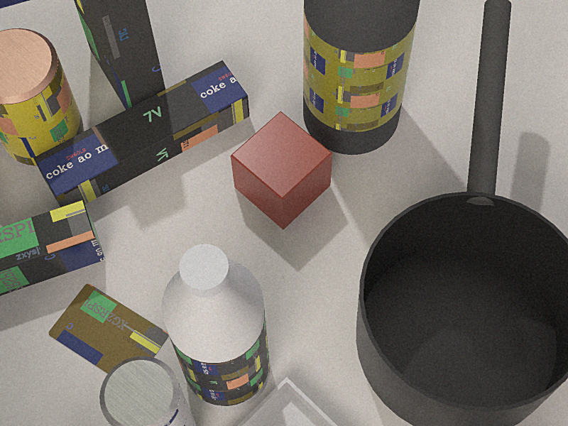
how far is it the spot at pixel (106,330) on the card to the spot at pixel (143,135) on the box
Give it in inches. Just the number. 6.7
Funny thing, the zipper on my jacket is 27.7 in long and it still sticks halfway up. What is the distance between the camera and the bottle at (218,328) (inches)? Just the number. 24
